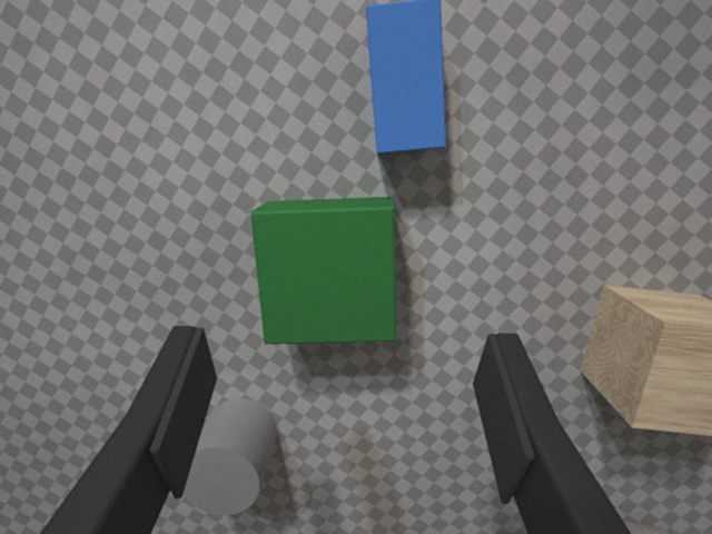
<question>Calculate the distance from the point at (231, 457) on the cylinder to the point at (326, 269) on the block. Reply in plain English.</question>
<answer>~9.7 centimetres</answer>
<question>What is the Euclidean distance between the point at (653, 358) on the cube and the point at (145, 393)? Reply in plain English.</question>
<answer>~17.8 centimetres</answer>
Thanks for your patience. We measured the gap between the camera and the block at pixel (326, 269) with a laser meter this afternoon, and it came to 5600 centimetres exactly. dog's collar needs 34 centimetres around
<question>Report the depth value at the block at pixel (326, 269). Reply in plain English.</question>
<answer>5600 centimetres can't be right. It looks like about 17.8 centimetres.</answer>
